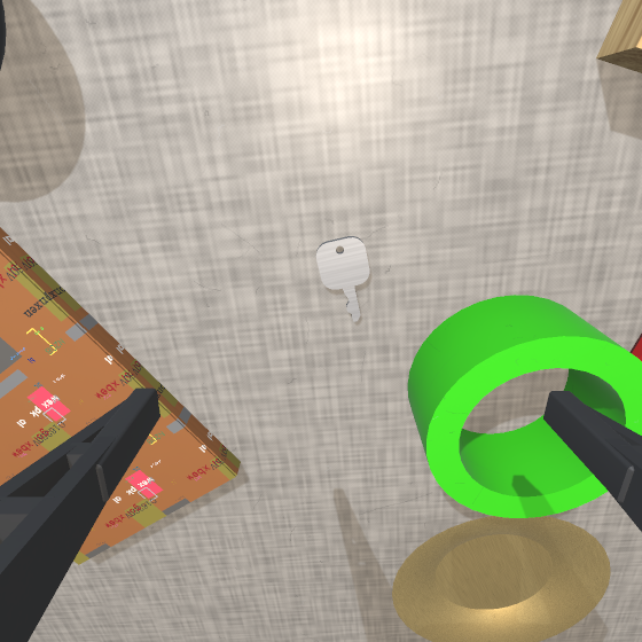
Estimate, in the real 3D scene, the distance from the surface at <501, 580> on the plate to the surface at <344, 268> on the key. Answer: 26.9 centimeters
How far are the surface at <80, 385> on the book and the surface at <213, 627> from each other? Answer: 24.9 centimeters
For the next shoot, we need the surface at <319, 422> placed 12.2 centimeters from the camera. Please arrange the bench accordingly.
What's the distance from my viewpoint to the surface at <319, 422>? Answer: 24.8 centimeters
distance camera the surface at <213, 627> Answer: 33.6 centimeters
